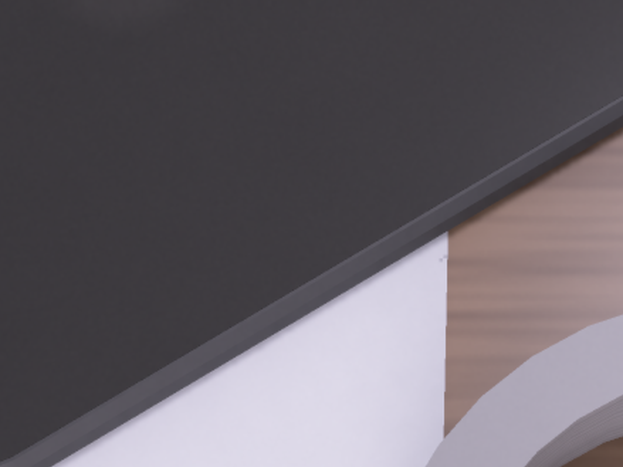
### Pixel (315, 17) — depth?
Maybe 29.9 cm.

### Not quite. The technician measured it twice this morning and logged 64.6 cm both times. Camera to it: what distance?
The depth is 64.6 cm.

